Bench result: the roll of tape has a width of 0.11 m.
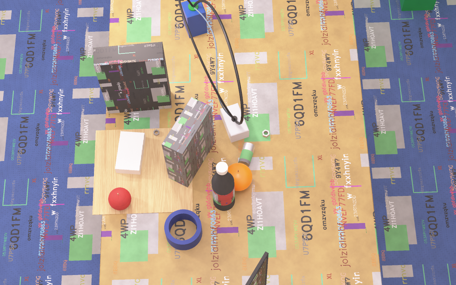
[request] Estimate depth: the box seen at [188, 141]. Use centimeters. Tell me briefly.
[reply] The camera is 249cm from the box seen at [188, 141].
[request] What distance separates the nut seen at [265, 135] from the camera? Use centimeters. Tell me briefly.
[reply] The camera is 276cm from the nut seen at [265, 135].
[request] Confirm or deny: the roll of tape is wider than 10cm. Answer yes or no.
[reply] Yes.
